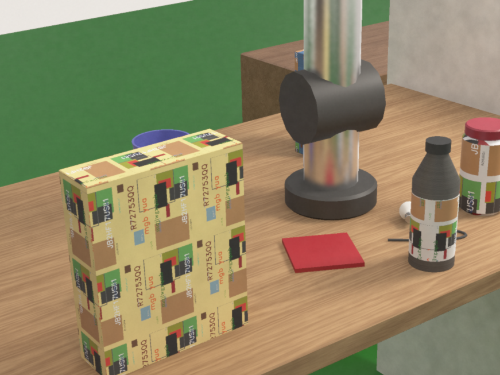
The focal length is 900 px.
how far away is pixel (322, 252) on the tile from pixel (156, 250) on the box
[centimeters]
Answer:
32.1 centimeters
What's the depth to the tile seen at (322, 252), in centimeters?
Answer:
116.8 centimeters
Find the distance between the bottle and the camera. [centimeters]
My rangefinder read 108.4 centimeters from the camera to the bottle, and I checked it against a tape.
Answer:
108.4 centimeters
